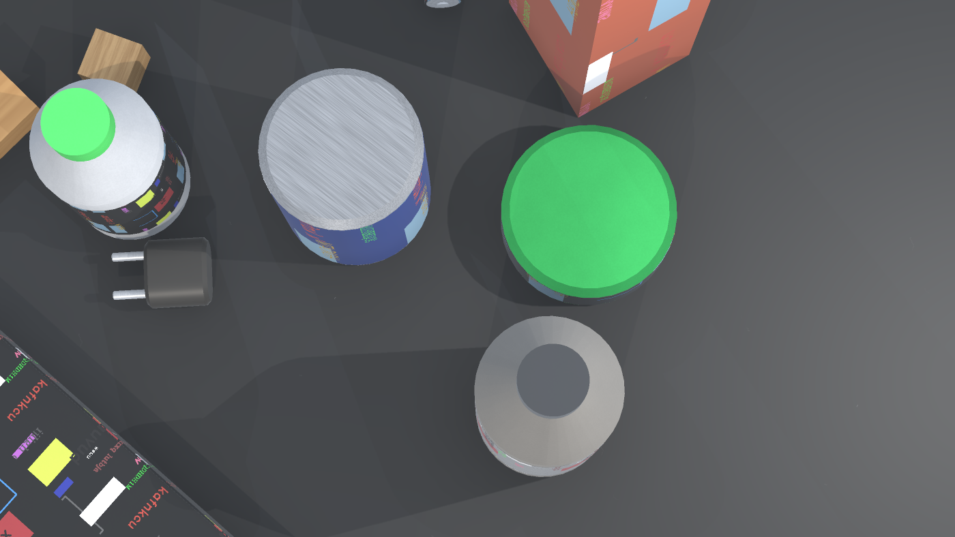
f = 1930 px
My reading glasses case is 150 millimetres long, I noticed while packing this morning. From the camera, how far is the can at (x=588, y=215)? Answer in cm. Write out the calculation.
True size ≈ 8.4 cm
Endpoints: (501, 215), (676, 215)
Size in pixels = 676 - 501 = 175 px
Depth = focal length × true size / size in pixels = 1930 × 8.4 / 175 = 92.6 cm
